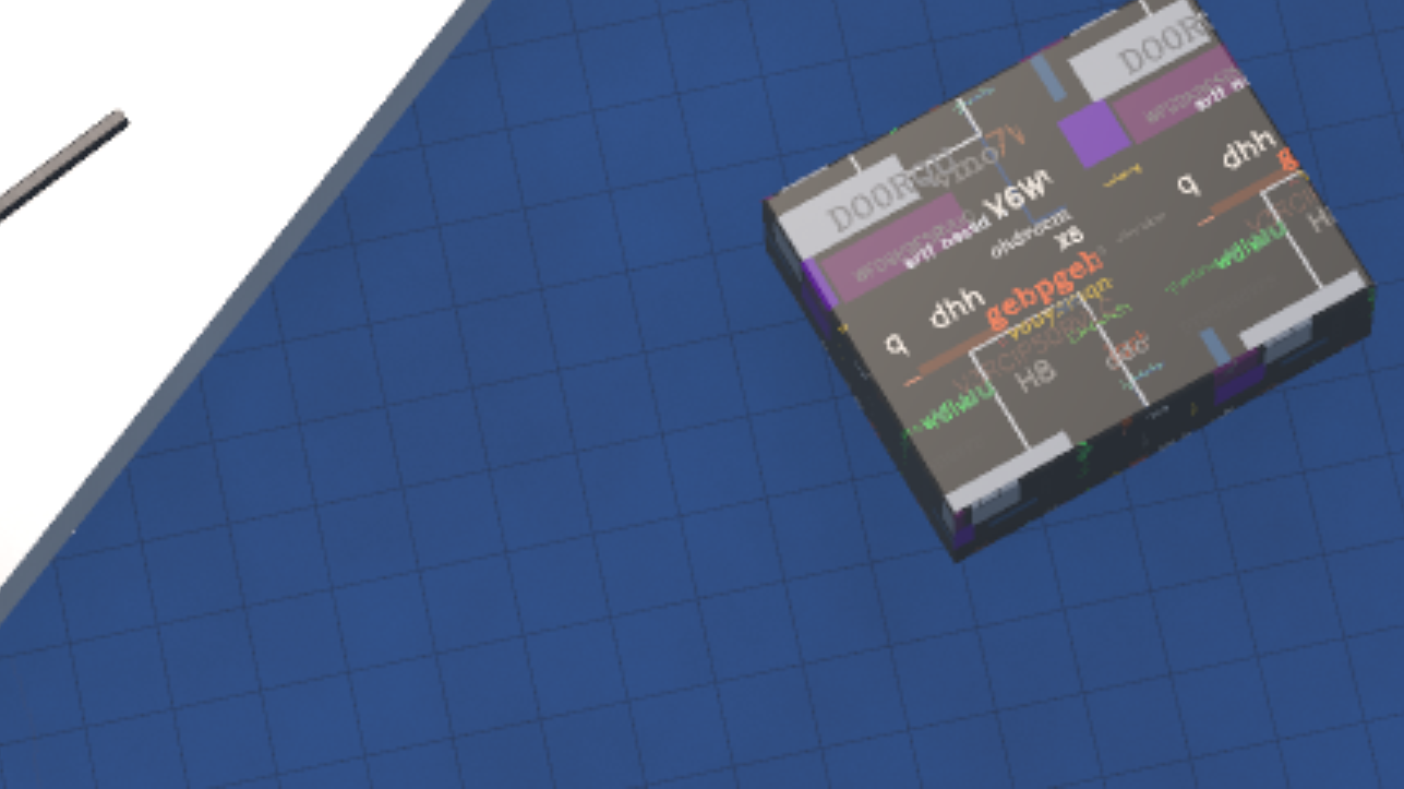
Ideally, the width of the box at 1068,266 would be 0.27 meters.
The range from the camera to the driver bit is 1.48 meters.
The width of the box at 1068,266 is 0.09 meters.
